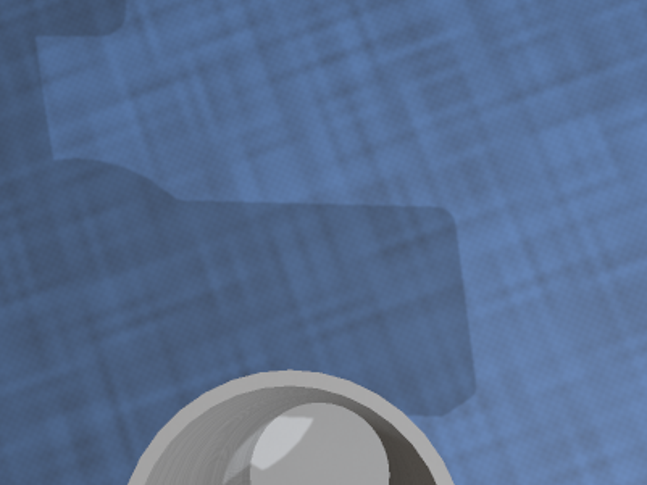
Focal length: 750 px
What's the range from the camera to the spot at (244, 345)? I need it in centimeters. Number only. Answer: 22.8
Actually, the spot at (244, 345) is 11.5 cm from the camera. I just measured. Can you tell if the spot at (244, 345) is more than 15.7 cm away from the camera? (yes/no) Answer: No
